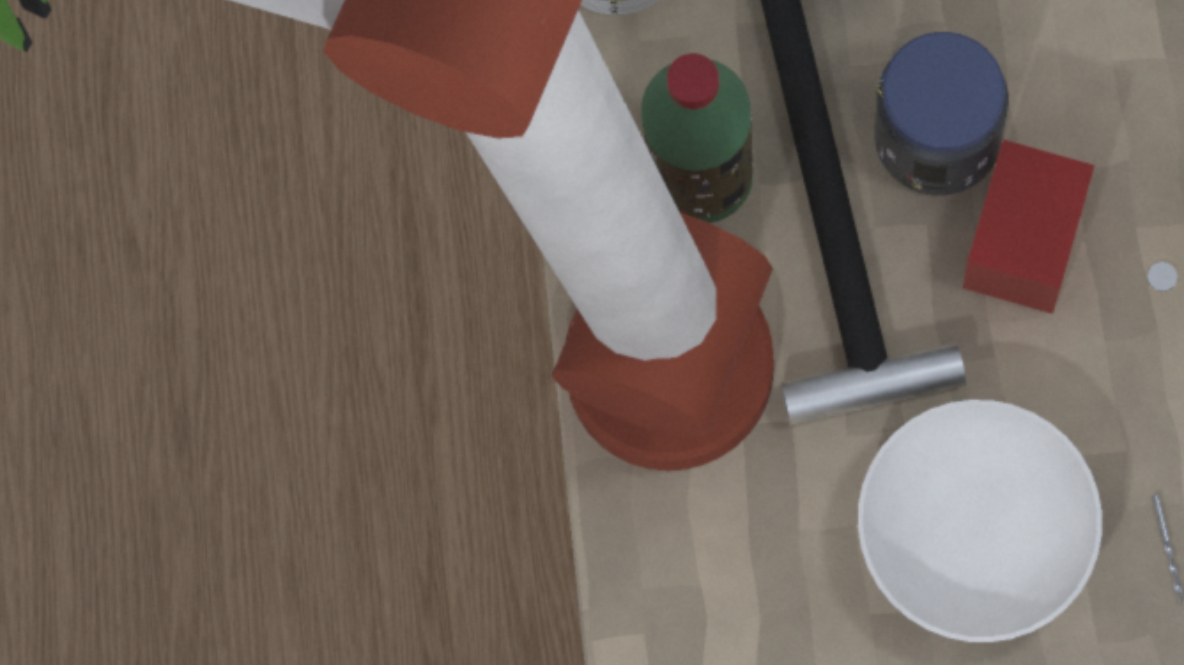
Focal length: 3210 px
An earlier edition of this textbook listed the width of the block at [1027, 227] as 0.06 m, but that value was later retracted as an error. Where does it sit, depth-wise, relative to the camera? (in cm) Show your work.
Actual size ≈ 5.7 cm
Opposite edges: (983, 213), (1073, 239)
Size in the image = √((1073 - 983)² + (239 - 213)²) = 94 px
Distance from the camera = focal length × actual size / size in the image = 3210 × 5.7 / 94 = 194.6 cm
